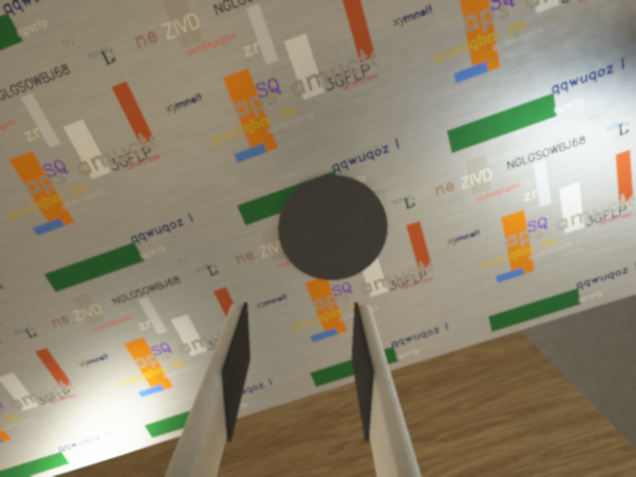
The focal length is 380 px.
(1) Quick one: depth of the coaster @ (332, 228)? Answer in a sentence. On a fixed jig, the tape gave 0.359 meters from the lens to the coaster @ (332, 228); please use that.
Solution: That's 0.359 meters.
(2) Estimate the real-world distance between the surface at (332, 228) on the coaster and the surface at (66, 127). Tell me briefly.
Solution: Straight line: 0.247 meters.
